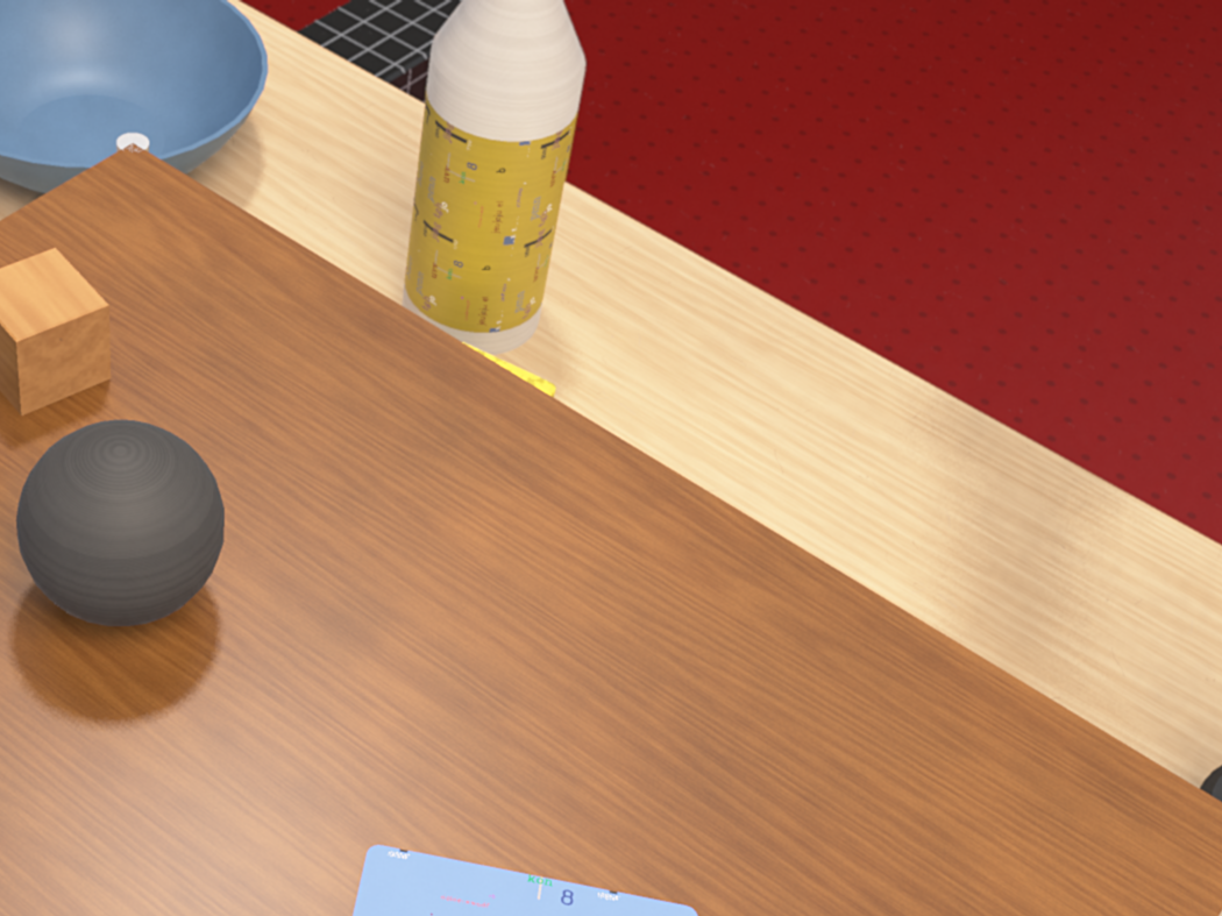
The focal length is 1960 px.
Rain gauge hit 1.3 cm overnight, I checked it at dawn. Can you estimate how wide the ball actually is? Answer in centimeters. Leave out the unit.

5.5

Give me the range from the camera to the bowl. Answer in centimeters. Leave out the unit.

105.2

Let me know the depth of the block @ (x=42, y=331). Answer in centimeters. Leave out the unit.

58.6

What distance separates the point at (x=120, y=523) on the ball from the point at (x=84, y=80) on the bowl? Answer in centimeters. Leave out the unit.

59.3

